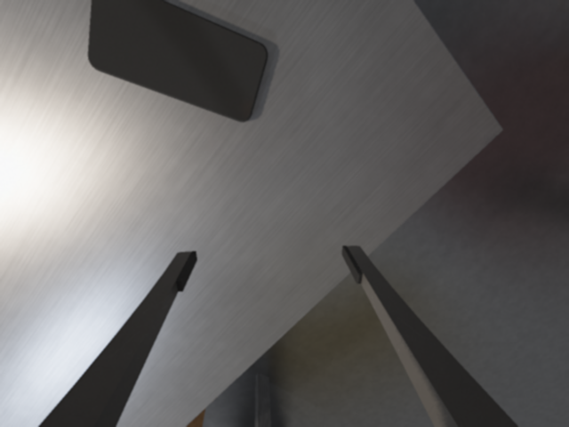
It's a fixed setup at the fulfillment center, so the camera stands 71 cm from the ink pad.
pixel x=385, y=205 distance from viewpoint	29.9 cm
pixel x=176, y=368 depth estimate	36.7 cm
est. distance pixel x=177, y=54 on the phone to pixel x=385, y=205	26.2 cm
